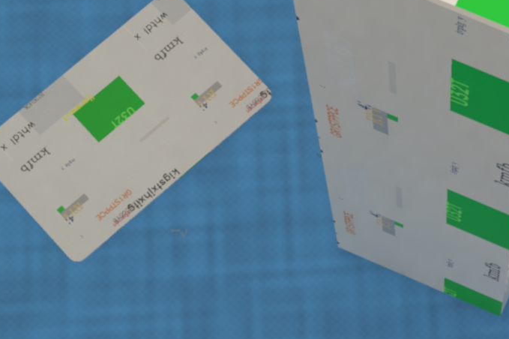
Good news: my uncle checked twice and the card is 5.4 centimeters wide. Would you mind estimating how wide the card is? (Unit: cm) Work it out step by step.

Real size = 5.4 cm (as stated)
Answer: 5.4 cm
